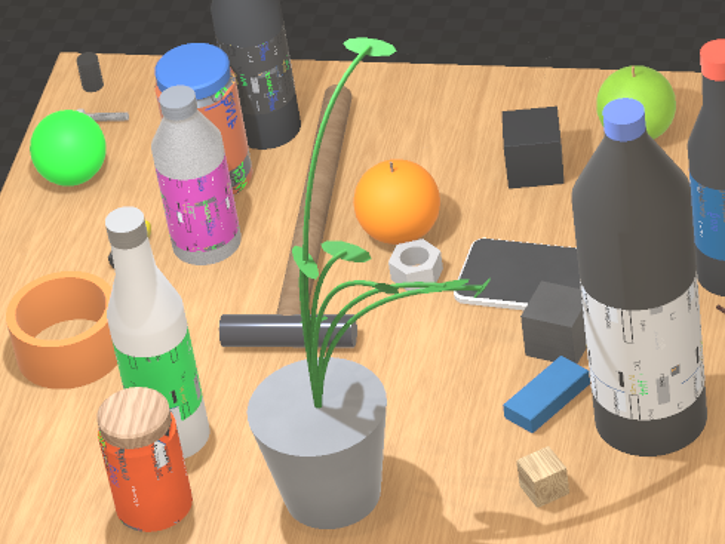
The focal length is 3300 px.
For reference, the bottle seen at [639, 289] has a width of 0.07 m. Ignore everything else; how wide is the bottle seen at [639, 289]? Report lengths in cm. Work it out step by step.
Real size ≈ 7.0 cm (given)
So the width is 7.0 cm.
